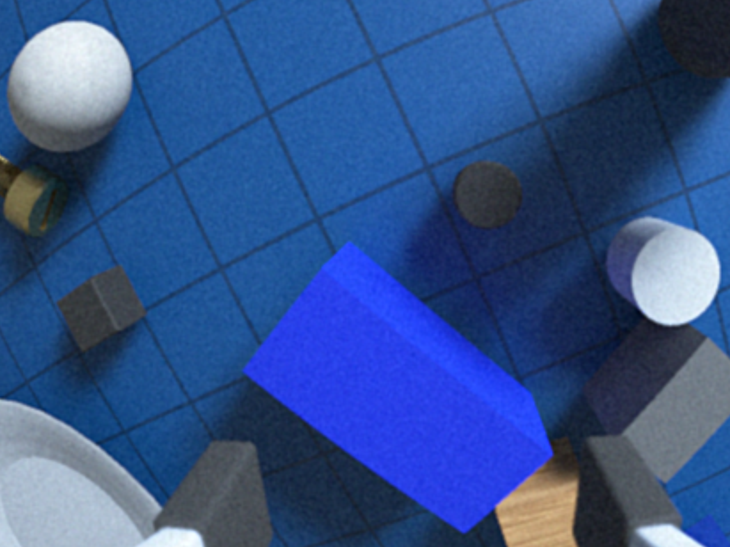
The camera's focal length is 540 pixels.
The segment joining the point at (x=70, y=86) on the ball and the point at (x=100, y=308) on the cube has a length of 0.09 m.
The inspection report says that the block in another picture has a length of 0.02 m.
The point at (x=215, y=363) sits 0.24 m from the camera.
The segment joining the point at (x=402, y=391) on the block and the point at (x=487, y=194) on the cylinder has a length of 0.07 m.
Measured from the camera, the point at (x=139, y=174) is 0.23 m away.
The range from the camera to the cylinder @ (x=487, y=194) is 0.19 m.
